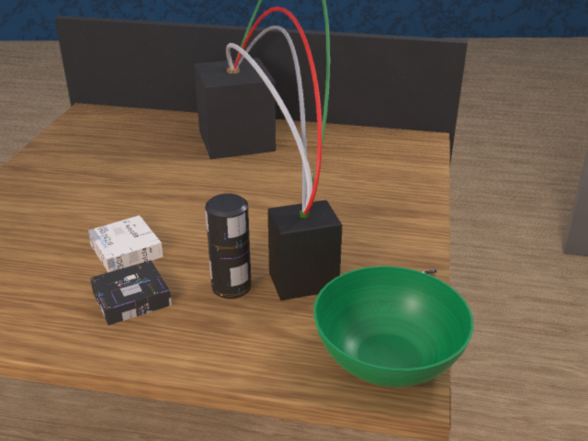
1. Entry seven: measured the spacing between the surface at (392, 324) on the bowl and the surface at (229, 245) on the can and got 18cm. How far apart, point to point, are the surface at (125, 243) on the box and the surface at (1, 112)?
184.3cm
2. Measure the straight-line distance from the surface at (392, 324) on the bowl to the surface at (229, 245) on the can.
18cm
